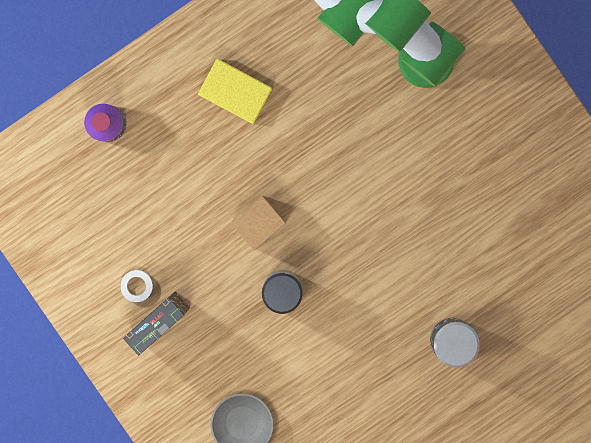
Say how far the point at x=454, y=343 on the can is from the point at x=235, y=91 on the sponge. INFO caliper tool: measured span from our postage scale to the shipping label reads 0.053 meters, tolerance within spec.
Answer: My estimate is 0.55 meters.
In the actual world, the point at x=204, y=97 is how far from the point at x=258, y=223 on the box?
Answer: It's about 0.23 meters.
